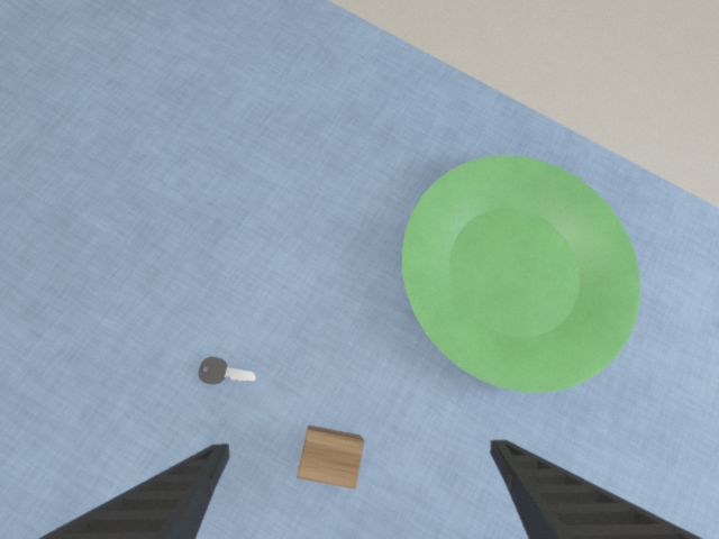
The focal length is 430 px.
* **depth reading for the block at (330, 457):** 26 centimetres
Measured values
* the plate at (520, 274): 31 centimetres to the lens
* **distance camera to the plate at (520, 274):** 31 centimetres
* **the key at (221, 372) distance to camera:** 28 centimetres
